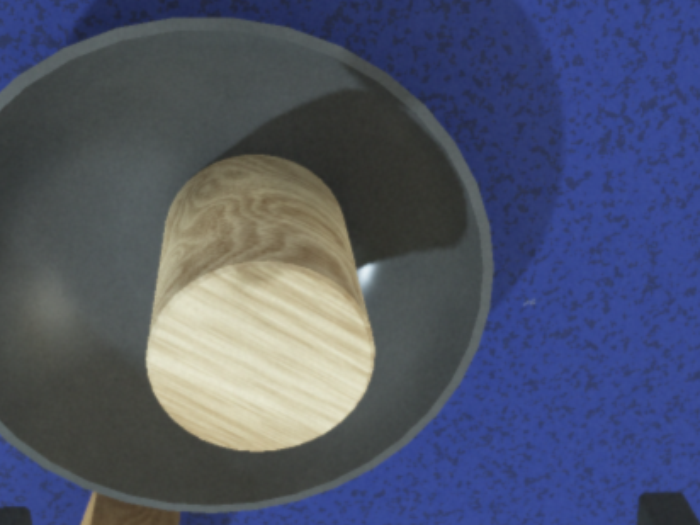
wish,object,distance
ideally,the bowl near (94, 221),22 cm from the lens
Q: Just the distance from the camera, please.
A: 27.8 cm from the camera.
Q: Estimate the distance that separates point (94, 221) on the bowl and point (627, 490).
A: I'd say 22.5 cm.
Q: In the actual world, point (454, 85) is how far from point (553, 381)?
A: I get 11.7 cm.
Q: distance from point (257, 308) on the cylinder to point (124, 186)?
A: Estimated: 7.9 cm.
